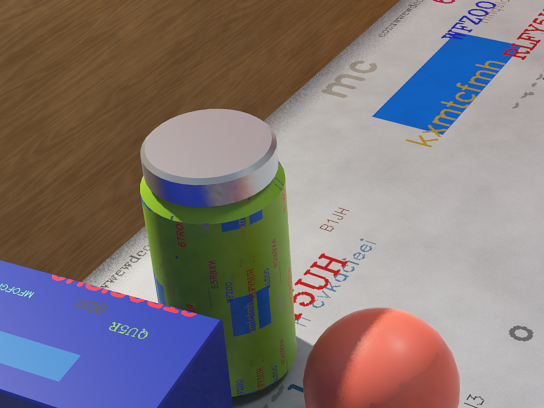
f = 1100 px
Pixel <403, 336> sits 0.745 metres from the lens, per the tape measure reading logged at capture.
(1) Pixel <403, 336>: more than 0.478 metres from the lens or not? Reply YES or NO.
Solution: YES
